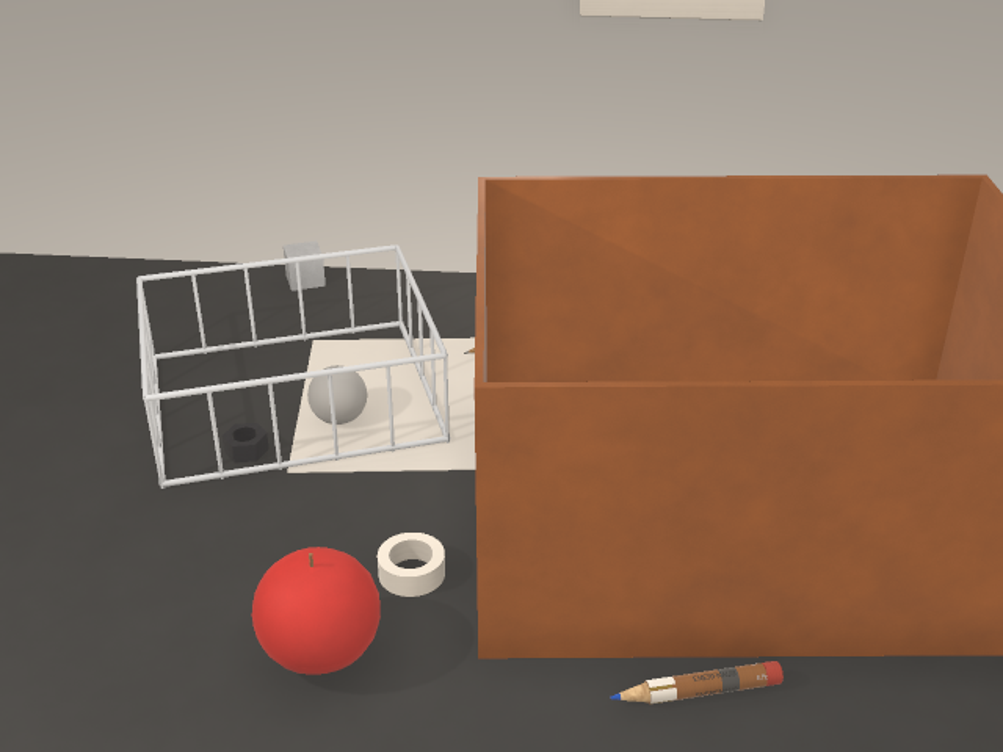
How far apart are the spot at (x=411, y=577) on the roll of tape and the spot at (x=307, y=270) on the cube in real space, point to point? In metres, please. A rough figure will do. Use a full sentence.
A string stretched from the spot at (x=411, y=577) on the roll of tape to the spot at (x=307, y=270) on the cube would measure 0.48 meters.
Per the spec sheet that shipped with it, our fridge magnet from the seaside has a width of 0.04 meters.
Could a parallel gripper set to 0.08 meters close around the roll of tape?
Yes
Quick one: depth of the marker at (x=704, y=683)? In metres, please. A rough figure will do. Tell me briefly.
The marker at (x=704, y=683) is at a depth of 0.8 meters.
